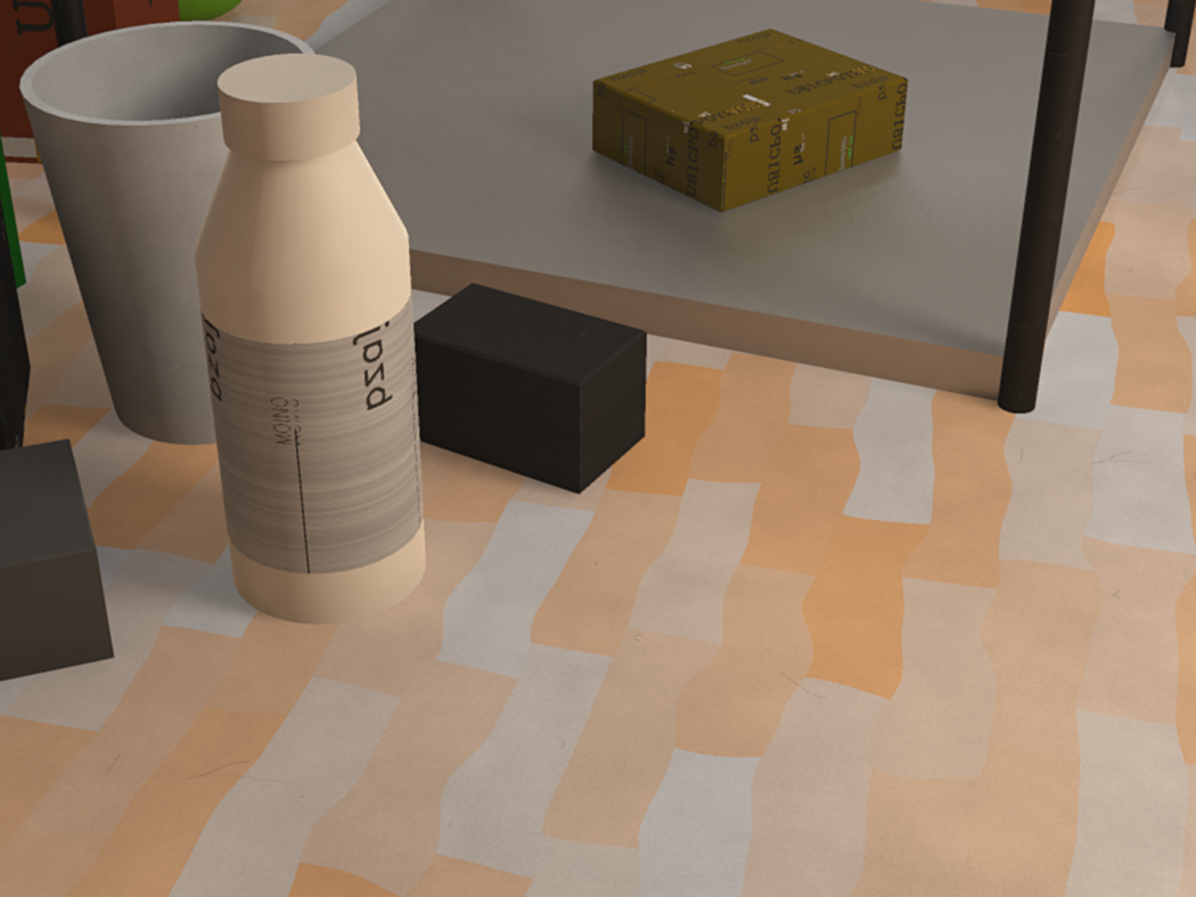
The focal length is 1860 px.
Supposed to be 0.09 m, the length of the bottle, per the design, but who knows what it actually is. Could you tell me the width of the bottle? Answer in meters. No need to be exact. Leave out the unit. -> 0.05
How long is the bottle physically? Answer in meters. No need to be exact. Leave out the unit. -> 0.13
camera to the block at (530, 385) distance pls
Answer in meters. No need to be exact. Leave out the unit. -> 0.48
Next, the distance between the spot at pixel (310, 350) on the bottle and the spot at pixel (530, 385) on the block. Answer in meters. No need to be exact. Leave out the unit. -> 0.09
